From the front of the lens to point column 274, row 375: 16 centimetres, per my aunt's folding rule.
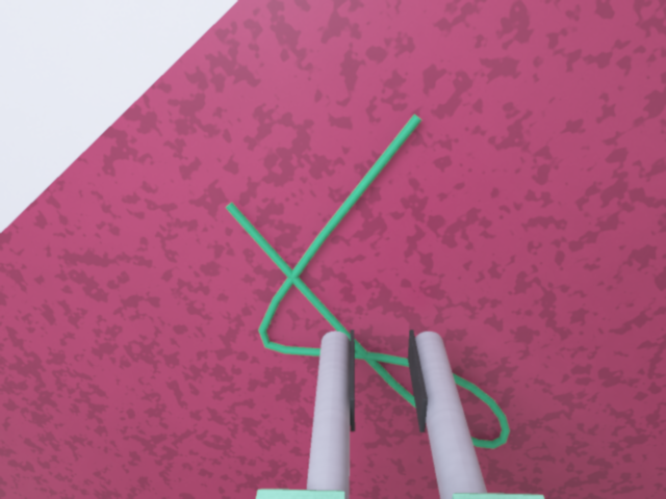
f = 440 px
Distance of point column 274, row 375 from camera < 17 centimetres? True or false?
true

